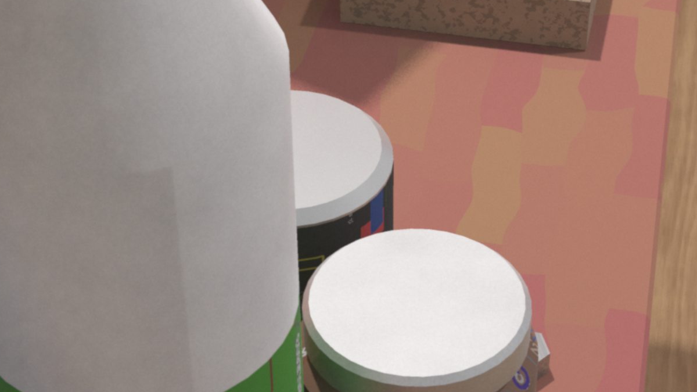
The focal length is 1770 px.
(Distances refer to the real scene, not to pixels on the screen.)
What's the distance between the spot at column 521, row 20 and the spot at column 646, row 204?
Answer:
about 0.129 metres
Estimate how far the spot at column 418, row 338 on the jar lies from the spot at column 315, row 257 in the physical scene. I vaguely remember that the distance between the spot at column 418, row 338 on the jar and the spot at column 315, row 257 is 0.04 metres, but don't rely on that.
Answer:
about 0.083 metres
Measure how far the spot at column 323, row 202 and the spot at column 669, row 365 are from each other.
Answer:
about 1.298 metres
